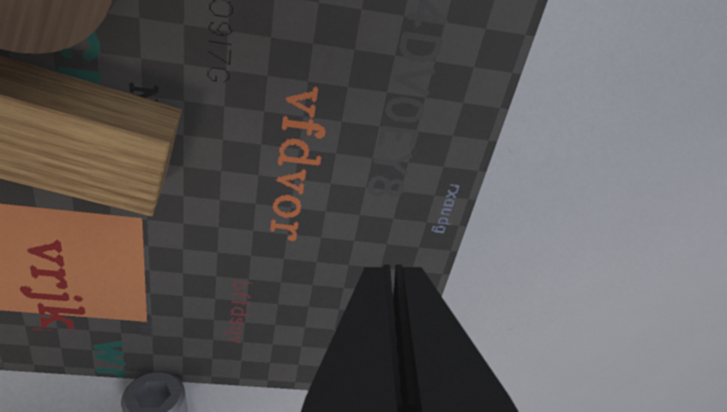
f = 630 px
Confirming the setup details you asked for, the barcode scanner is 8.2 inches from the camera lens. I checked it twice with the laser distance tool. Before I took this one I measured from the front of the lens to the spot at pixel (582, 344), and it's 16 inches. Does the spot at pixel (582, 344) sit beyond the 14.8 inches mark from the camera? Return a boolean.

true

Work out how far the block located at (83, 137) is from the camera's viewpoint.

It's 10.2 inches away.

